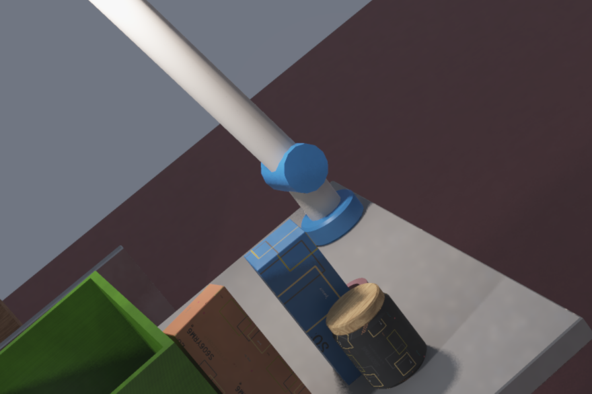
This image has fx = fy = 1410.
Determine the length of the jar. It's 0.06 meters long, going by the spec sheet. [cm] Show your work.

Real size ≈ 6.0 cm (your figure)
There's nothing to calculate: the length is 6.0 cm.
